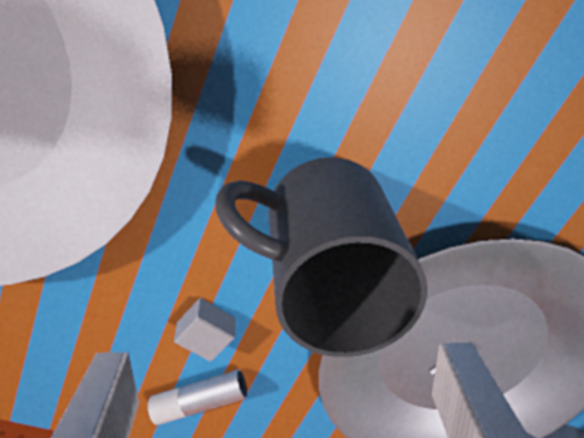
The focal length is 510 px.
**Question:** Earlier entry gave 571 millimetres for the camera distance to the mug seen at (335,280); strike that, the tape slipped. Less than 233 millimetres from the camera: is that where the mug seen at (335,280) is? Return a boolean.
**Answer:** false

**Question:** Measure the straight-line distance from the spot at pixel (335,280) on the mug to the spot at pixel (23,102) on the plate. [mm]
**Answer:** 198

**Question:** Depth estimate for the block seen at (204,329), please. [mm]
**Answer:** 327

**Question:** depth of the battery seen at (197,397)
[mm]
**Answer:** 363

